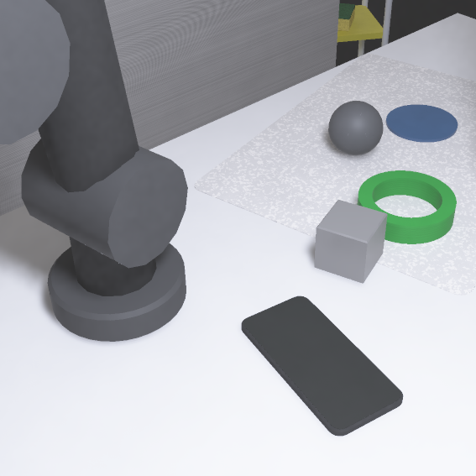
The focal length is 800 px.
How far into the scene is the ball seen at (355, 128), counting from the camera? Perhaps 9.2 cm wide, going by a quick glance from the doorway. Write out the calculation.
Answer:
Real span ≈ 6.5 cm
Opposite edges: (328, 128), (383, 128)
Span in pixels = 383 - 328 = 55 px
Depth = focal length * real span / span in pixels = 800 * 6.5 / 55 = 94.5 cm
